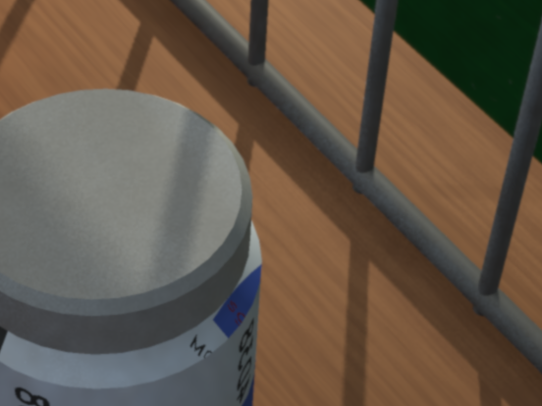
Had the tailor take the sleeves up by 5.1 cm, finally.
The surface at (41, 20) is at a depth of 44.1 cm.
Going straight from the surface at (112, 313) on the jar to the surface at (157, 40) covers 19.6 cm.
